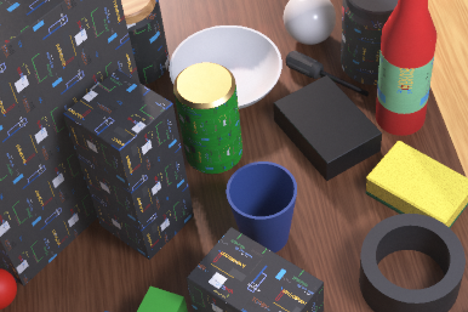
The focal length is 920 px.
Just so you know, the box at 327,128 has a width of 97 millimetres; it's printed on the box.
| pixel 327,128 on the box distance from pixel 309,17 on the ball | 135 millimetres |
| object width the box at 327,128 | 97 millimetres |
